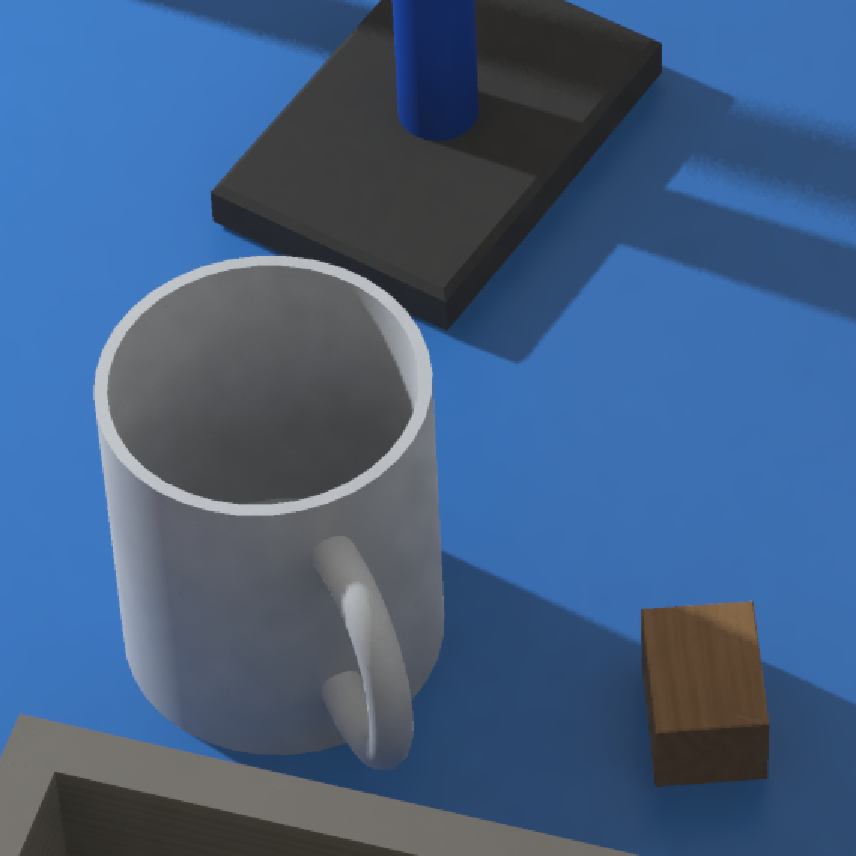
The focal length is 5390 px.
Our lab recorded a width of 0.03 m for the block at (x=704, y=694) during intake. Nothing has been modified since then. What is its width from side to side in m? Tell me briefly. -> 0.03 m wide.
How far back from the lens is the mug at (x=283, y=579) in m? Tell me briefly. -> Depth: 1.34 m.
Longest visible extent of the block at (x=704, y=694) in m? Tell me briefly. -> 0.05 m end to end.
